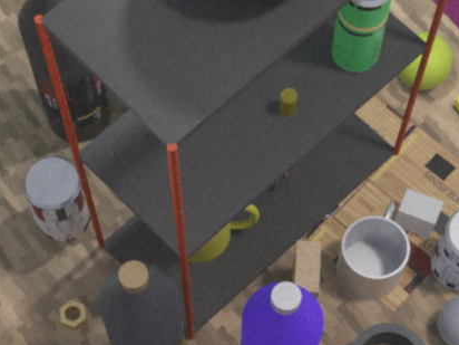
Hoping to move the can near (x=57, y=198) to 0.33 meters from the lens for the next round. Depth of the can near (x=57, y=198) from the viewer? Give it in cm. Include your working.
Physical size ~ 6.8 cm
Edge pixels: (30, 206), (83, 191)
Apparent size = sqrt((83 - 30)**2 + (206 - 191)**2) = 55 px
Focal length ~ 1110 px
Distance from the camera = focal length * physical size / apparent size = 1110 * 6.8 / 55 = 137.2 cm
